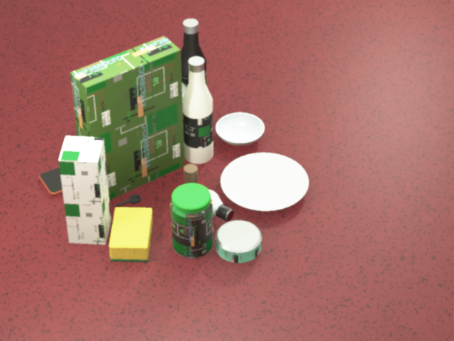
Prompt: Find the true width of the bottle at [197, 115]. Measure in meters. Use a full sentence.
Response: Measured across, the bottle at [197, 115] comes to 0.06 m.

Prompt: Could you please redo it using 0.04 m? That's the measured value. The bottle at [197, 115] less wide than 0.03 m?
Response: No

